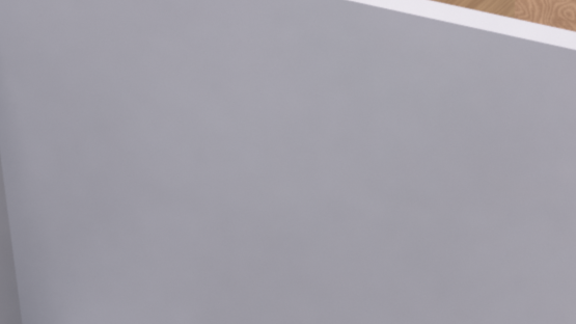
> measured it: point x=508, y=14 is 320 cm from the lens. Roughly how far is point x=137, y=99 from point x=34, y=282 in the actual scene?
15.8 cm
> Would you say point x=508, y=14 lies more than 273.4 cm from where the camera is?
Yep
